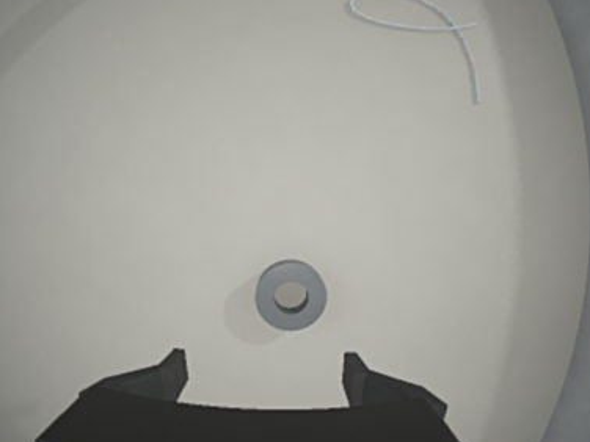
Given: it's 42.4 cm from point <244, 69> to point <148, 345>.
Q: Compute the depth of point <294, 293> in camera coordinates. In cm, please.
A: Around 40.2 cm.
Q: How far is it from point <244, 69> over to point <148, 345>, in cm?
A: 42.4 cm.
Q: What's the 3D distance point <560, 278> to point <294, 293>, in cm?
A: Around 54.4 cm.
